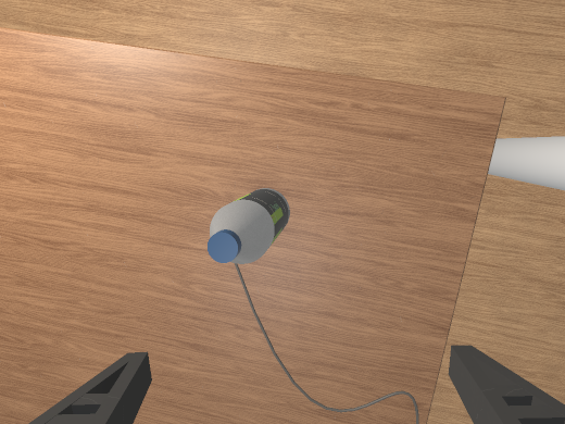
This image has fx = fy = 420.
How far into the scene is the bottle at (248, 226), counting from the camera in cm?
Maybe 42.6 cm.

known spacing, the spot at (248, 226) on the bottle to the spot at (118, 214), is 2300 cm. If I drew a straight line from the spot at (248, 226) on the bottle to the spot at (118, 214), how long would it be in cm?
2300 cm can't be right. It looks like about 30.1 cm.

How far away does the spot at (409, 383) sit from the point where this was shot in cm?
60.9 cm or so.

